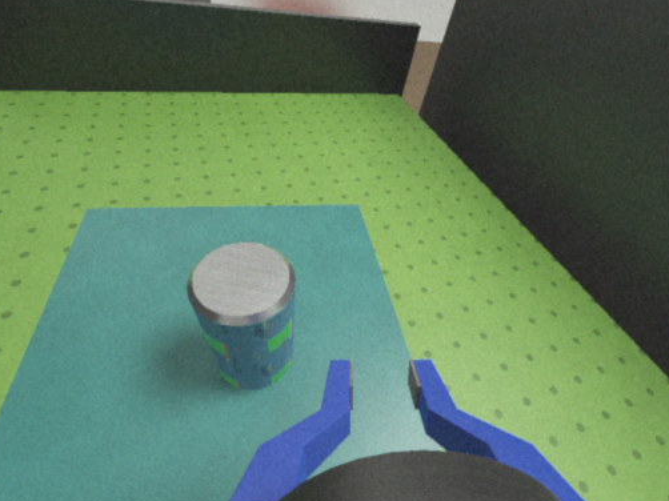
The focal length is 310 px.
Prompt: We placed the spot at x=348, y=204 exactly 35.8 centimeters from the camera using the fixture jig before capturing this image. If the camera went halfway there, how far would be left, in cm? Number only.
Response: 17.9

